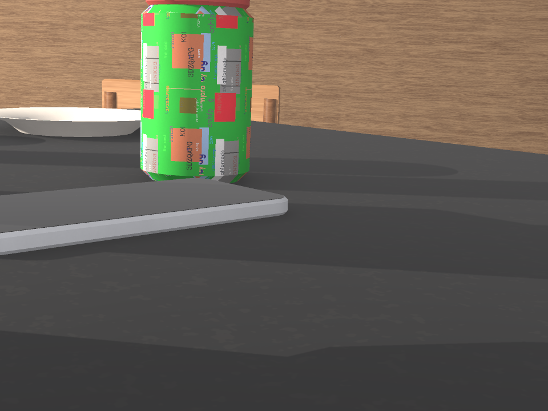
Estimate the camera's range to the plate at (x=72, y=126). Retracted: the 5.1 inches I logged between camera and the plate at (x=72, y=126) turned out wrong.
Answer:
27 inches
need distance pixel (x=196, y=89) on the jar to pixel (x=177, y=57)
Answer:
0.8 inches
